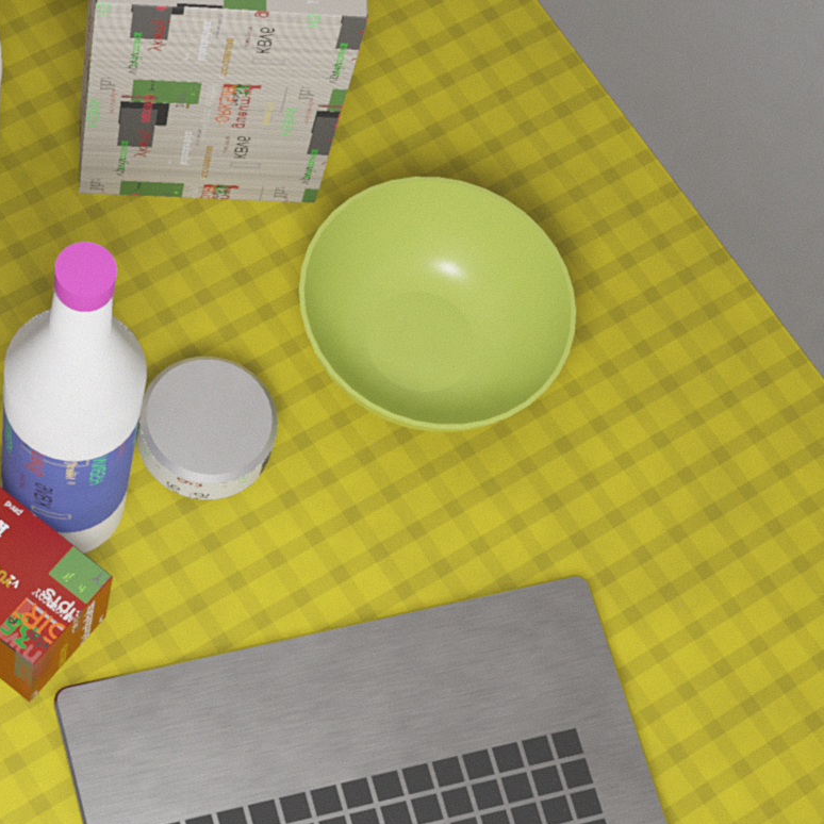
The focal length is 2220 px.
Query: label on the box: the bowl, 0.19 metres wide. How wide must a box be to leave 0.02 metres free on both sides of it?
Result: 0.23 metres
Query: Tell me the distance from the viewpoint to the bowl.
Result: 1.63 metres
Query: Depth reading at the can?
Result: 1.54 metres
